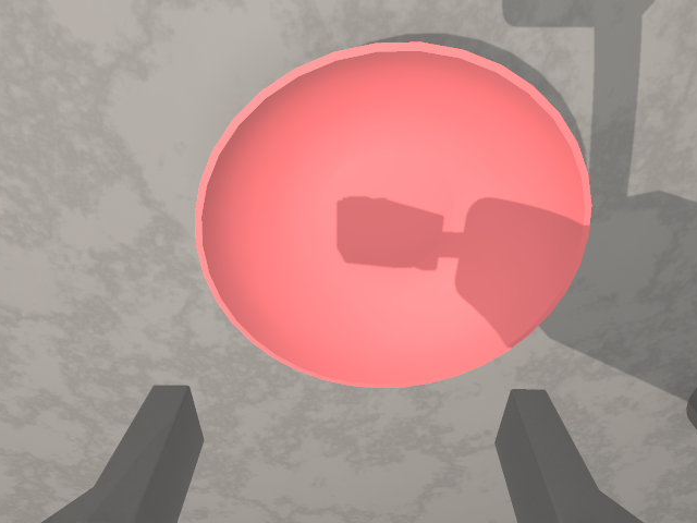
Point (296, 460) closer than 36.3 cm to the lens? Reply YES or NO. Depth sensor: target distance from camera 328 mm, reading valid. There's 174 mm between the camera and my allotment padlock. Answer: YES
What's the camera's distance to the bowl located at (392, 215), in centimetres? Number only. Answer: 21.5
